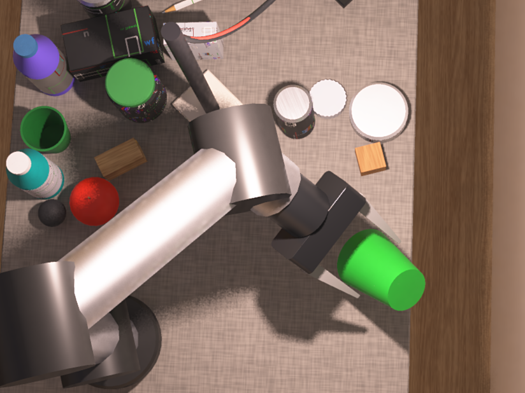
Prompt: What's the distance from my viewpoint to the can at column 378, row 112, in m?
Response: The depth is 1.94 m.

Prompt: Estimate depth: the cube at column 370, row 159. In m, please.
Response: Roughly 1.93 m from the viewpoint.

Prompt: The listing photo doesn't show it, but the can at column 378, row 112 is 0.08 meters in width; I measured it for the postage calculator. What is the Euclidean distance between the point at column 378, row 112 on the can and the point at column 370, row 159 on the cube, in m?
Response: I get 0.07 m.

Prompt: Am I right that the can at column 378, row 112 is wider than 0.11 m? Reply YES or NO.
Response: NO

